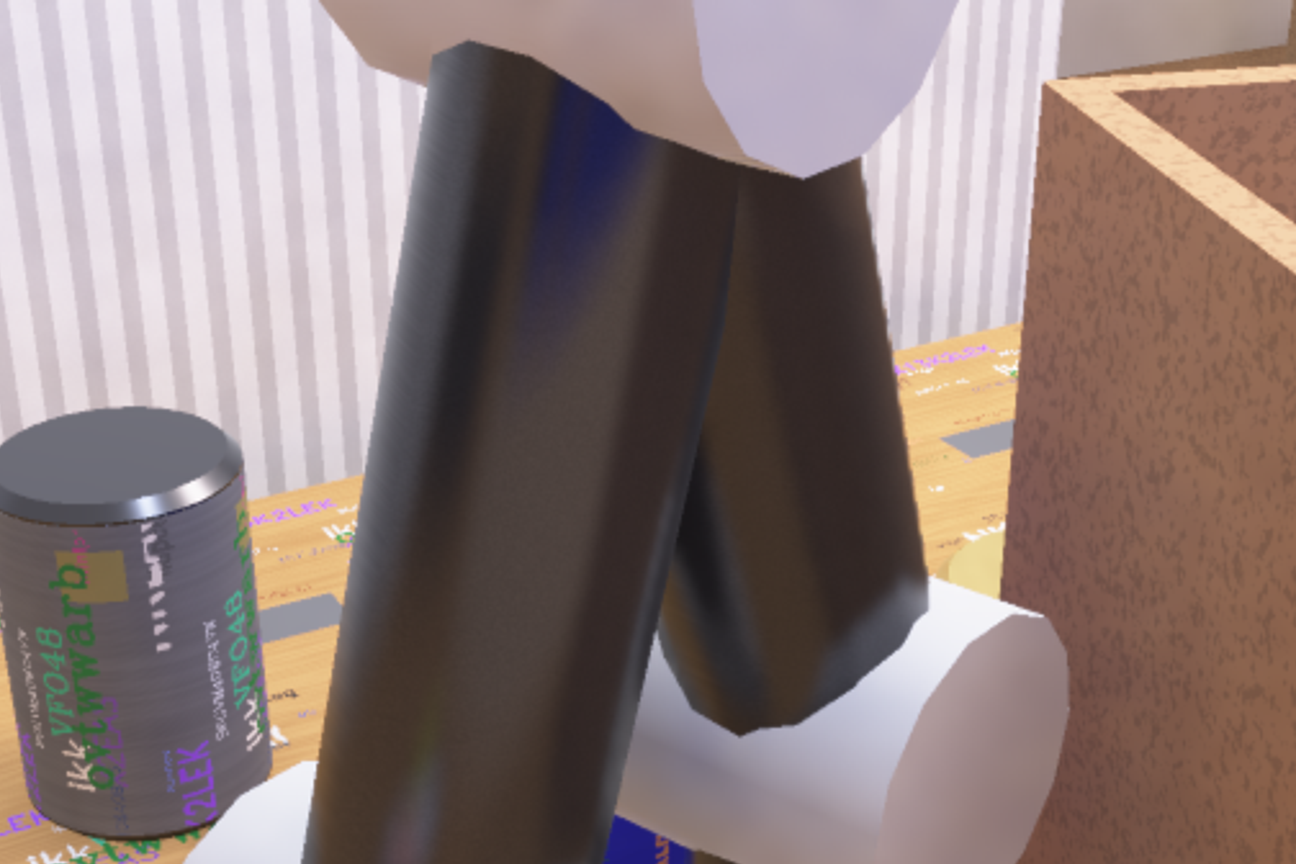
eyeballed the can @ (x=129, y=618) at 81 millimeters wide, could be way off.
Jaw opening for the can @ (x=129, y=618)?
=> 71 millimeters
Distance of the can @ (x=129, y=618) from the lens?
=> 613 millimeters
